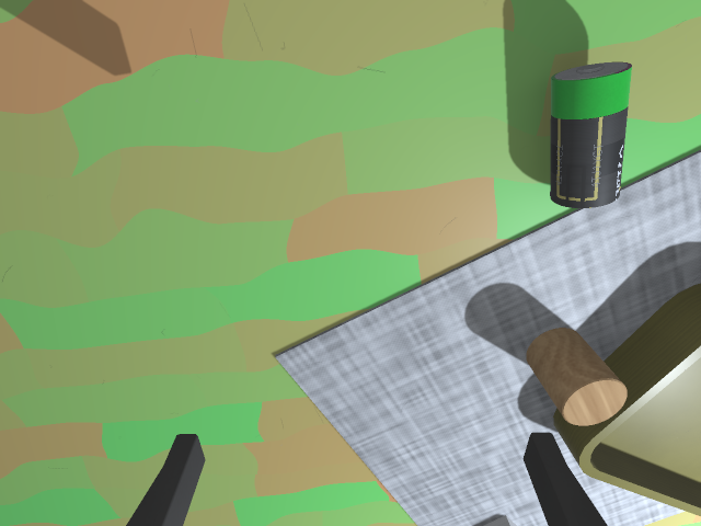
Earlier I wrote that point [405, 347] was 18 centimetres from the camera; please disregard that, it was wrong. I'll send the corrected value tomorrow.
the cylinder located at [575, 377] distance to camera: 20 centimetres
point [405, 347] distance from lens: 22.6 centimetres
